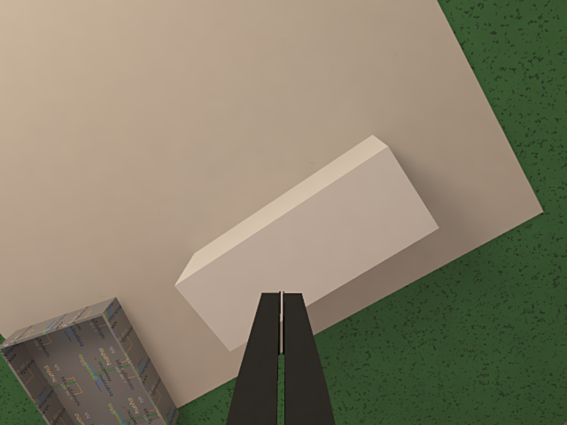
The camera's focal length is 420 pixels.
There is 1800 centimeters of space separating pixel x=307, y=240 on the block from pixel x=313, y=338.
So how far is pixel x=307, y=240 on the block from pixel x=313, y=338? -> I think there's been a mix-up: it looks like 12 centimeters, not 1800 centimeters.
